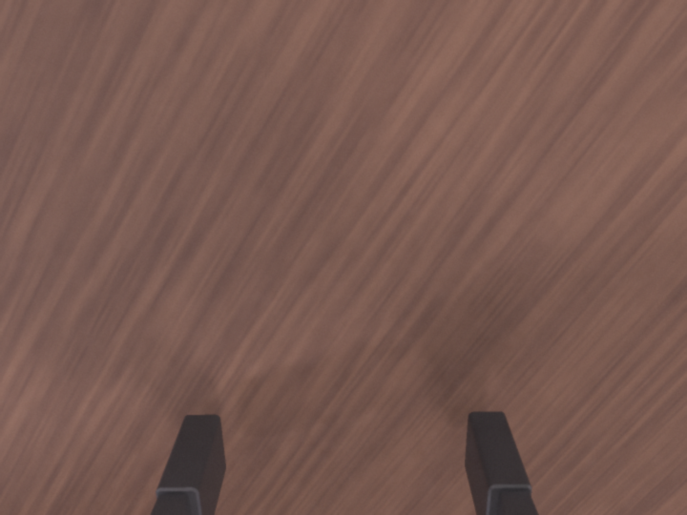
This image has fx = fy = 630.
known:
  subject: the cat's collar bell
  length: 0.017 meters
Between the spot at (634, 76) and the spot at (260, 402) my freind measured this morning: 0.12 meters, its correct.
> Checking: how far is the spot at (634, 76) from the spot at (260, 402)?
0.12 meters
